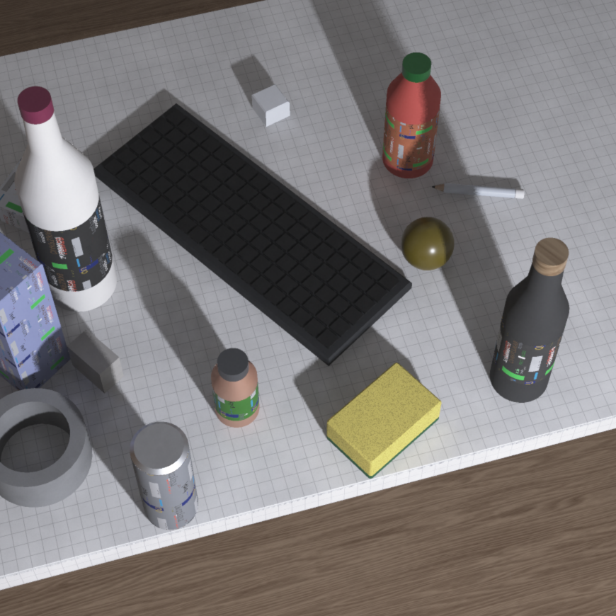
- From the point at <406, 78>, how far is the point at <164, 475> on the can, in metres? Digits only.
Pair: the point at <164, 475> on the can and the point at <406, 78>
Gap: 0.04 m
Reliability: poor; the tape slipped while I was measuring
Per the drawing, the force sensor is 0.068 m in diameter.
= 0.5
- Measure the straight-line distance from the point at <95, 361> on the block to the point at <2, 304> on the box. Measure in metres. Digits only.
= 0.15
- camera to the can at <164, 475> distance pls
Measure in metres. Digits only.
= 1.25
